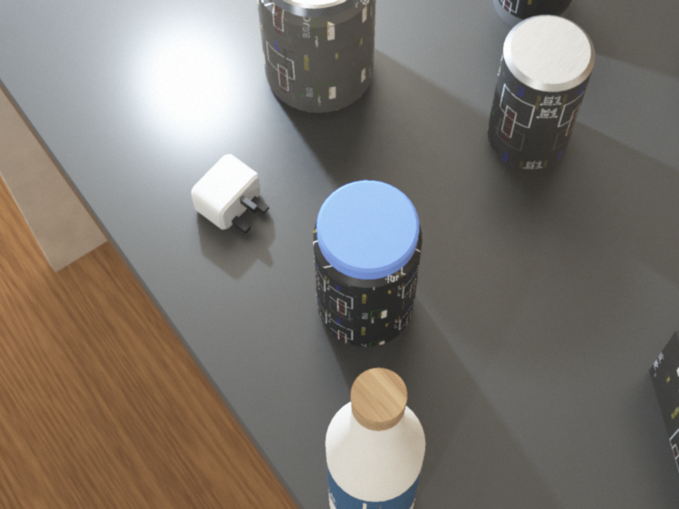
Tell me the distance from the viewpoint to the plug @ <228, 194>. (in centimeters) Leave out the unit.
91.2
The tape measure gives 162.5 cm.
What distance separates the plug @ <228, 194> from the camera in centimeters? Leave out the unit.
162.5
